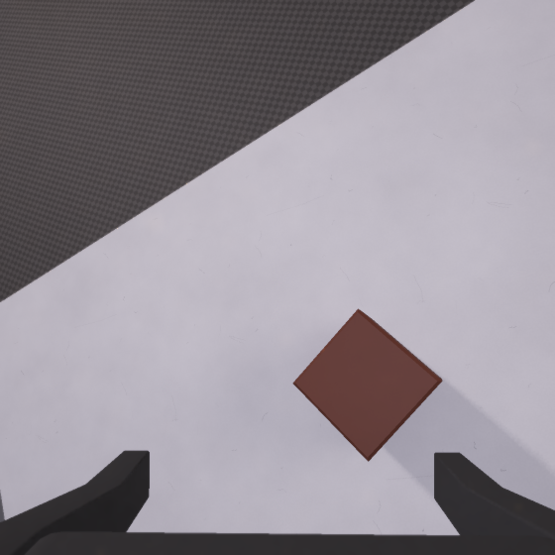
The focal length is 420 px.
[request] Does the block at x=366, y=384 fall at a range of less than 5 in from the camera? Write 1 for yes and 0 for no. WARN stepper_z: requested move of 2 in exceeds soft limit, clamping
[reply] 0
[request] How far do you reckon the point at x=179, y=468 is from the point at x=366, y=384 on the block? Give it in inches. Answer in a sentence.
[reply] The 3D distance between the point at x=366, y=384 on the block and the point at x=179, y=468 comes to 6 in.
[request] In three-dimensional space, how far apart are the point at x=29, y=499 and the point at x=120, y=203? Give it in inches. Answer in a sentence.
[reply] The Euclidean distance from the point at x=29, y=499 to the point at x=120, y=203 measures 42 in.
